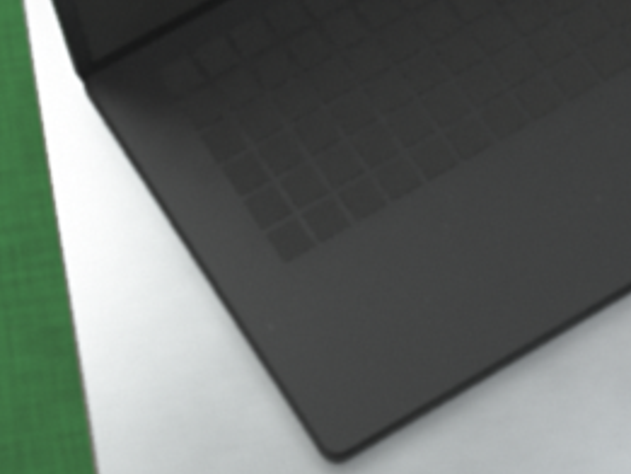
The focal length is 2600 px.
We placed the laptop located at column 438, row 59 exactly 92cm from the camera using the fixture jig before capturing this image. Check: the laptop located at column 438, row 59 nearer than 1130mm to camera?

yes

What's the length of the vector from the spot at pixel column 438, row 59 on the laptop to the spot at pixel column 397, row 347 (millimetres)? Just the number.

110

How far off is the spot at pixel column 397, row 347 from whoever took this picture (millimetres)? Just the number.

877

